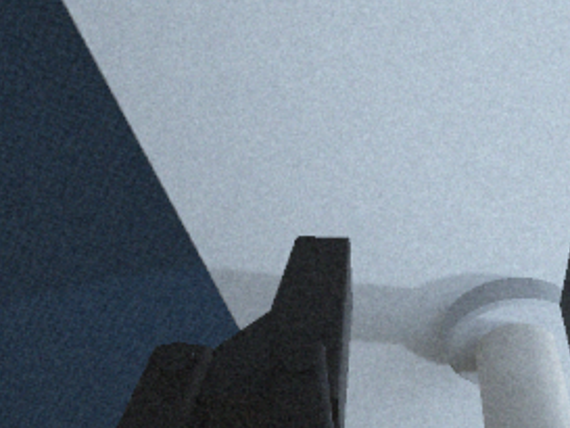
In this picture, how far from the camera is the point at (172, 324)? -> roughly 190.6 centimeters
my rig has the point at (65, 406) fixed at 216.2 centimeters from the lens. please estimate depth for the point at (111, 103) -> roughly 148.5 centimeters
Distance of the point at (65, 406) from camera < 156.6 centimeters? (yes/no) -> no
